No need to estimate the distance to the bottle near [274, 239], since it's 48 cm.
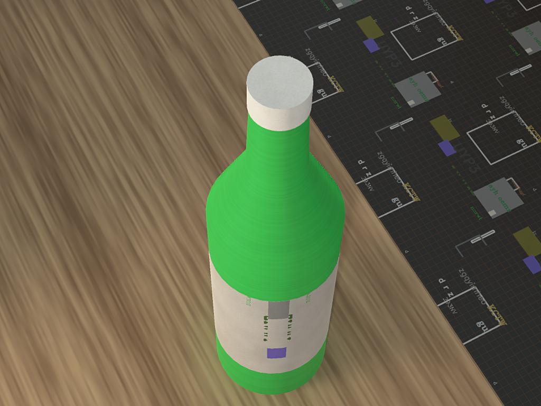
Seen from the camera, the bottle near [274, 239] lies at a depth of 48 cm.
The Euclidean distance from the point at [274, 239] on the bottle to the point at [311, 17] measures 127 cm.
